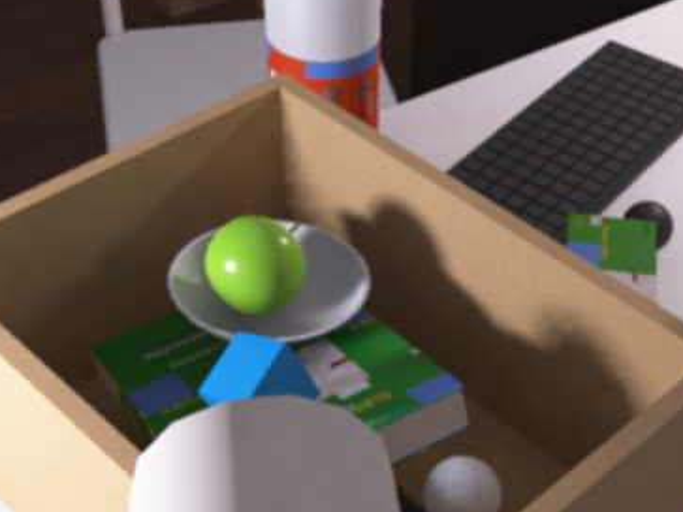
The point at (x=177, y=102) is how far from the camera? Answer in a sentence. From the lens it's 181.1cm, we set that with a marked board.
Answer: The z-distance from the camera to the point at (x=177, y=102) is 181.1cm.
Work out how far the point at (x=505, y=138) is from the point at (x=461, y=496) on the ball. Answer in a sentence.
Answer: The distance from the point at (x=461, y=496) on the ball to the point at (x=505, y=138) is 44.3cm.
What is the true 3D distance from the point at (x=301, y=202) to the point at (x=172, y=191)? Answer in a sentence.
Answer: The direct distance between the point at (x=301, y=202) and the point at (x=172, y=191) works out to 9.9cm.
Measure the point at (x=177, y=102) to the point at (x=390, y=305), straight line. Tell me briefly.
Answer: Straight-line distance, the point at (x=177, y=102) to the point at (x=390, y=305): 101.5cm.
